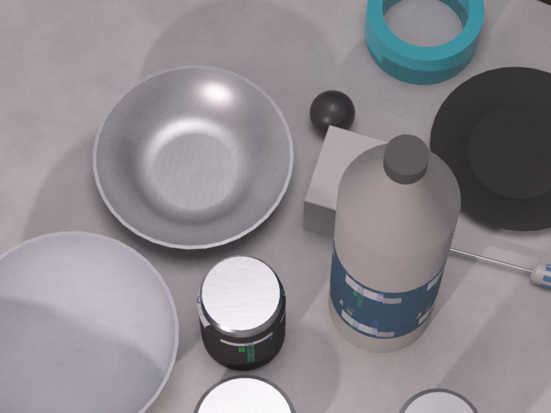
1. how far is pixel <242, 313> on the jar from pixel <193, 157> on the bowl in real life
Around 21 cm
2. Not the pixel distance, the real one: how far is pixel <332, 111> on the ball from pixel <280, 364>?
Around 22 cm
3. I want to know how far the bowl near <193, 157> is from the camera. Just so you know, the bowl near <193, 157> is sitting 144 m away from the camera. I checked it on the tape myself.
That 144 m doesn't fit this picture. I'd estimate 144 cm.
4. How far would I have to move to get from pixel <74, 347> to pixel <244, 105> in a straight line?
Around 26 cm
